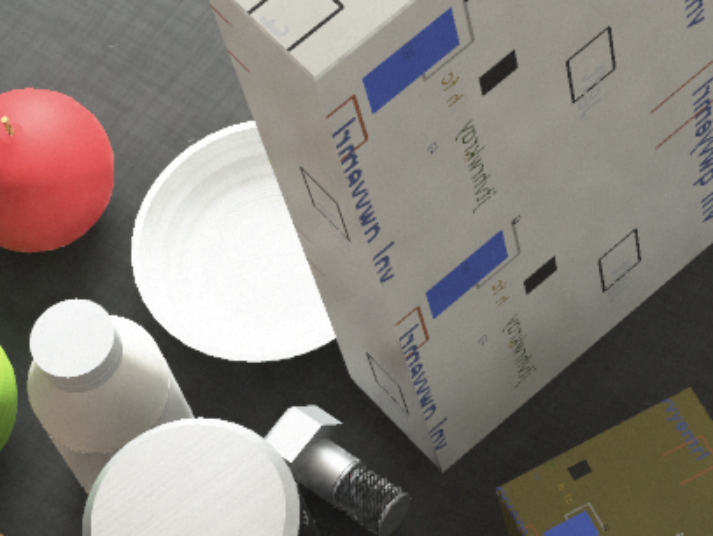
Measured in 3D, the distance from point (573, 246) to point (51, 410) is 19.3 cm.
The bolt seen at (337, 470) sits 95.2 cm from the camera.
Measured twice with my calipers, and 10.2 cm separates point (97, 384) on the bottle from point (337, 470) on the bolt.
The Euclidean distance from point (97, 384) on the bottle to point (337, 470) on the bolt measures 10.2 cm.
